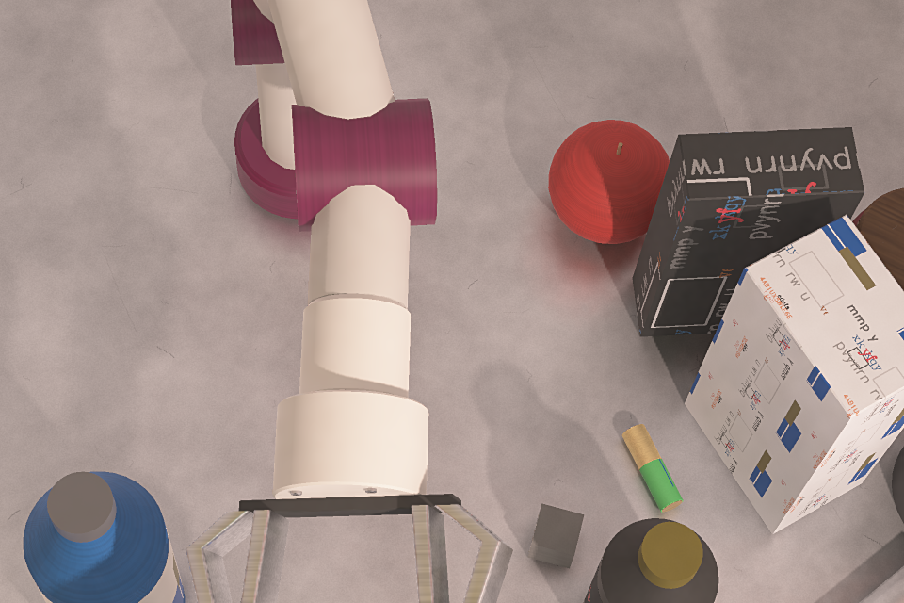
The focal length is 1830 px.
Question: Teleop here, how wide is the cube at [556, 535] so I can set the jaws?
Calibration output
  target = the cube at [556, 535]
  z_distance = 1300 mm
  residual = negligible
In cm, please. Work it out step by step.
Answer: Distance: about 130.0 cm (from the question)
Edge pixels: (534, 530), (577, 541)
Size in the image = sqrt((577 - 534)^2 + (541 - 530)^2) = 44 px
Physical size = distance * size in the image / focal length = 130.0 * 44 / 1830 = 3.1 cm
